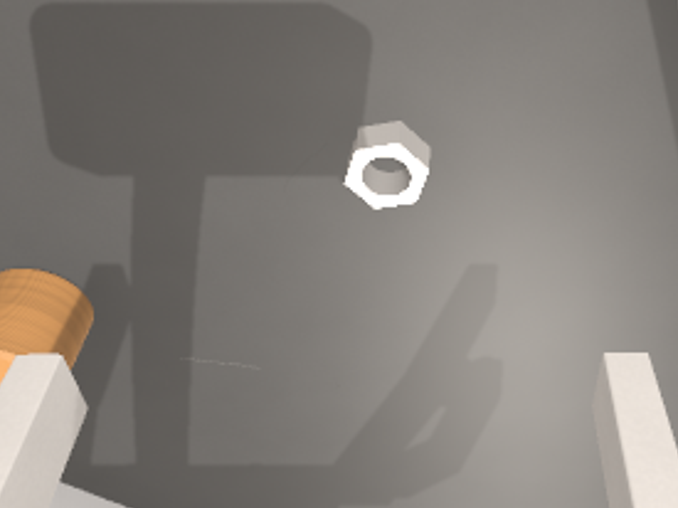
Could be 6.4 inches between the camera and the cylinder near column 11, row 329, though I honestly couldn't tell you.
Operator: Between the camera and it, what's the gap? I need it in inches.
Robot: 7.8 inches
